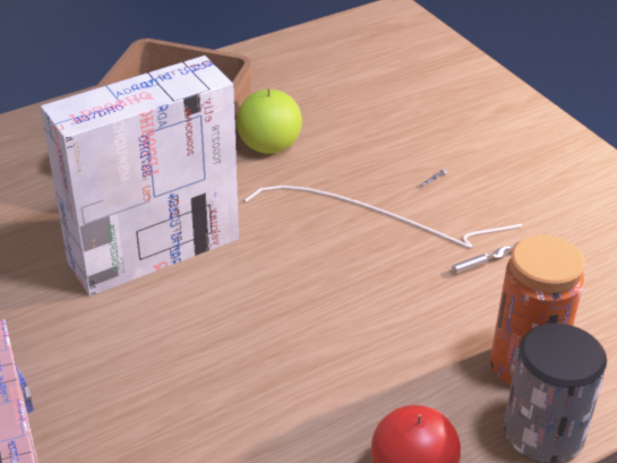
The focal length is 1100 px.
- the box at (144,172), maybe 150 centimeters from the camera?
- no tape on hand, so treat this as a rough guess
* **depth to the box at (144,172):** 108 centimeters
